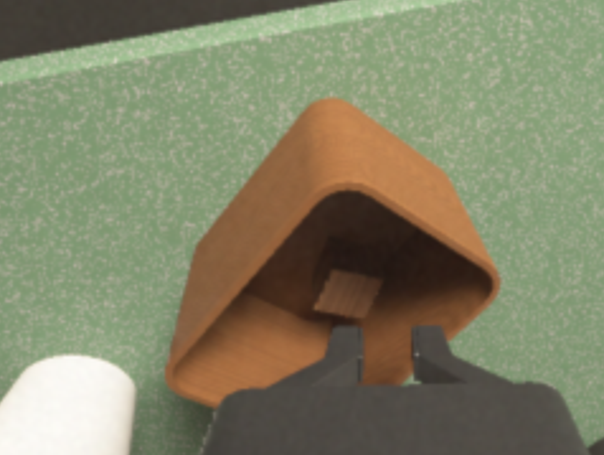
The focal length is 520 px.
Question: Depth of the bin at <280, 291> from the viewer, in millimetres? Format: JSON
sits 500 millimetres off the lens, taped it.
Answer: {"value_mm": 500}

